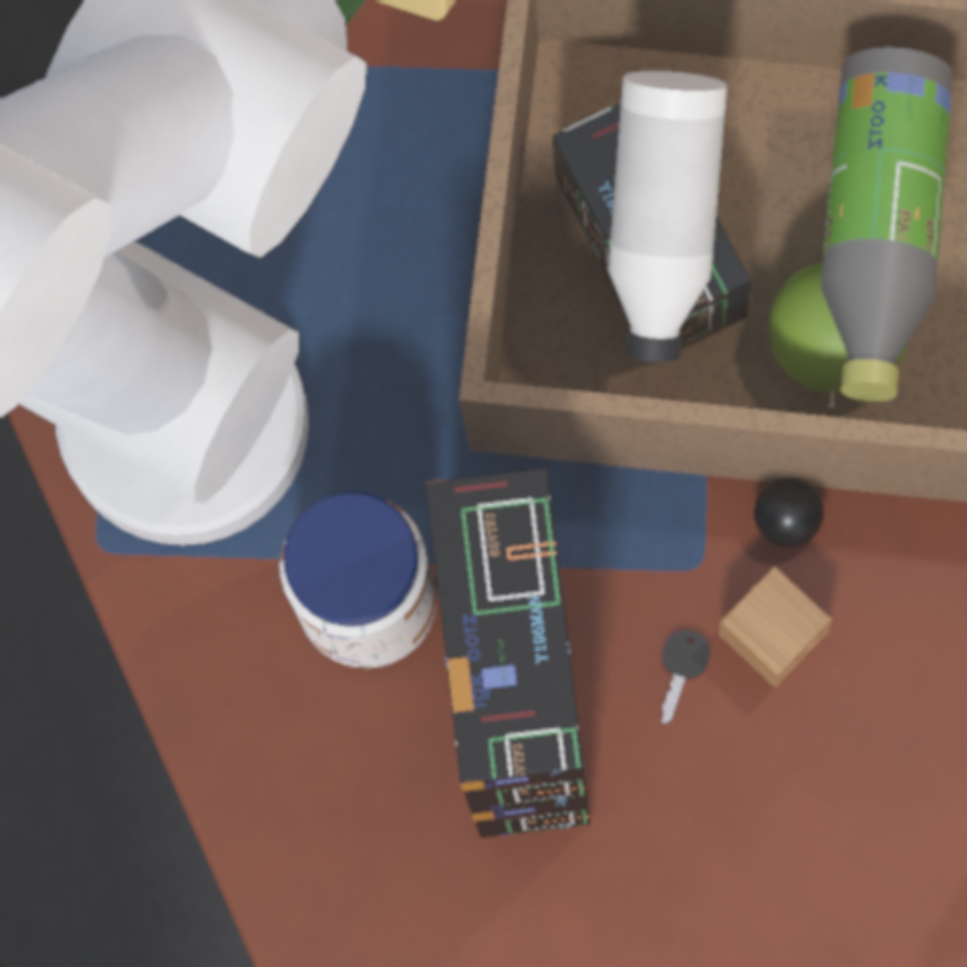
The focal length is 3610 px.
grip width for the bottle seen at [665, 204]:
6 cm
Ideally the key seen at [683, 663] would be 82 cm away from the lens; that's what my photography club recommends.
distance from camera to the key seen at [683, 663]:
203 cm
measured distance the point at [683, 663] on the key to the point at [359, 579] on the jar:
21 cm
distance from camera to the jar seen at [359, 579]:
191 cm
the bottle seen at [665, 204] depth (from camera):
192 cm
